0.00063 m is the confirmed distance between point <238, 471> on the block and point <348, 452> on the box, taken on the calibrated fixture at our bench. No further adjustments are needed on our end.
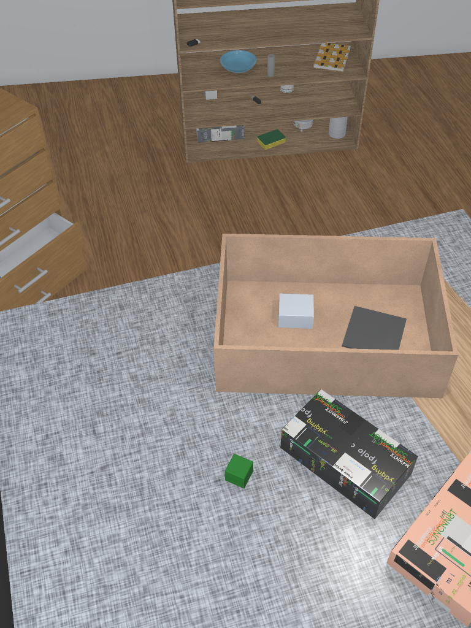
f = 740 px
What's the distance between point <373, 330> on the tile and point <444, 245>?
0.278 m

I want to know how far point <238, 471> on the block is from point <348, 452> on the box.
It looks closer to 0.167 m, so I'd double-check that 0.00063 m.

